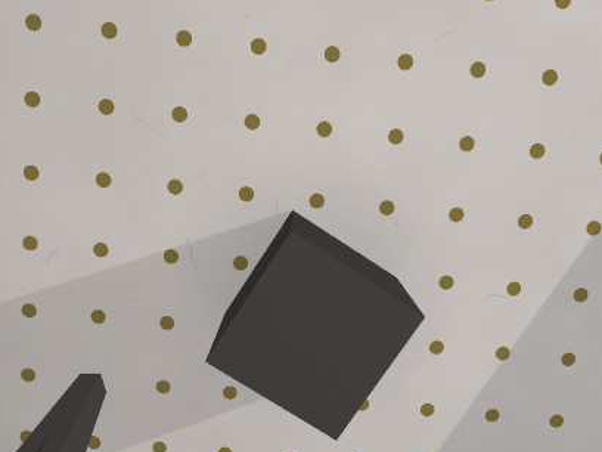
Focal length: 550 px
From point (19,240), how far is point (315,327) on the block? 5 inches
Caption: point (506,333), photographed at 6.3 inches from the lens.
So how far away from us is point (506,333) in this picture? 6.3 inches
